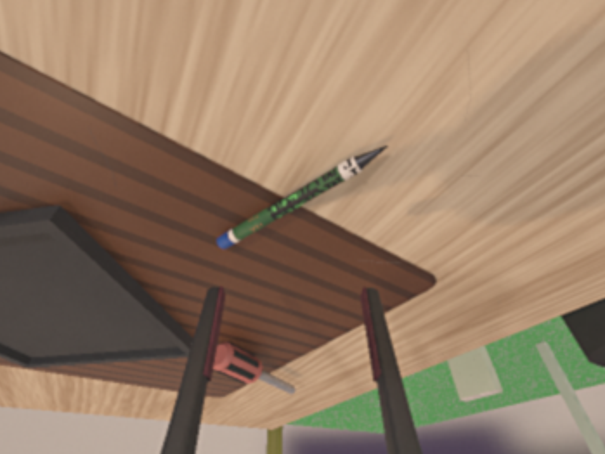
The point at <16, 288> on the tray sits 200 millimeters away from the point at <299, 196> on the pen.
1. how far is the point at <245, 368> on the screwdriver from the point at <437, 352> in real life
189 millimeters
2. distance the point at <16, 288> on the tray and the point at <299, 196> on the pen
200 millimeters
